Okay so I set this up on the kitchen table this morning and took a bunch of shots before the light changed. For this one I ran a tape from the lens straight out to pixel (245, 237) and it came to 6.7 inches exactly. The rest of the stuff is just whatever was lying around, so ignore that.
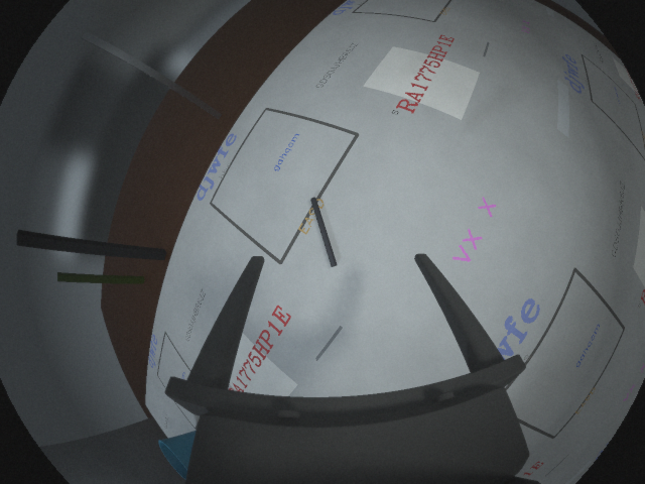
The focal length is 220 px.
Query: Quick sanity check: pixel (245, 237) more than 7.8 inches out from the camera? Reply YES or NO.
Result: NO
